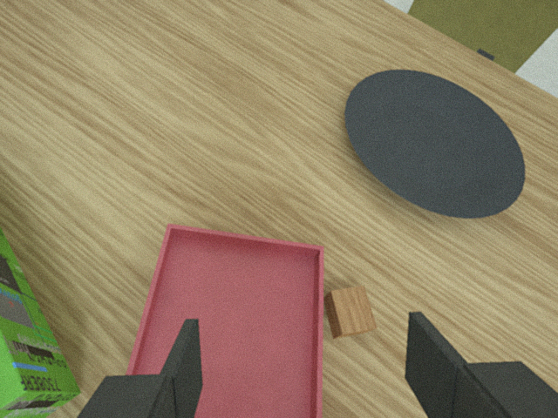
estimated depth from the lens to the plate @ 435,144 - 0.441 m
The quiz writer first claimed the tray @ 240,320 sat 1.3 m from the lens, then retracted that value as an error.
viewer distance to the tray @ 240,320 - 0.291 m
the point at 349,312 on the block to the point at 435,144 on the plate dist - 0.275 m
